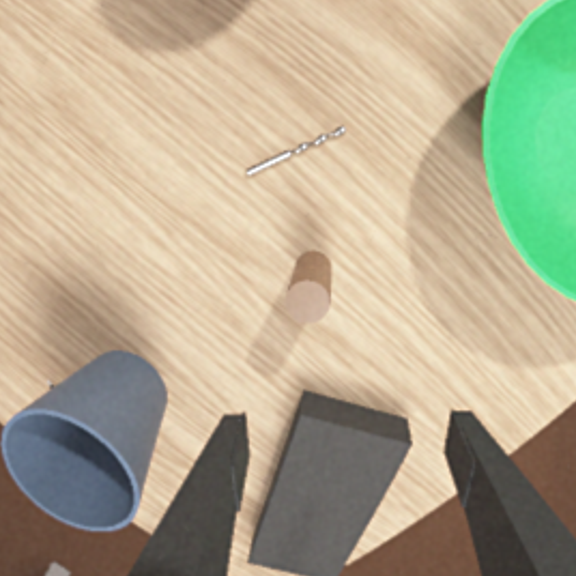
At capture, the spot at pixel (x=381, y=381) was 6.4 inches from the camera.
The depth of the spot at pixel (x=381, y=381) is 6.4 inches.
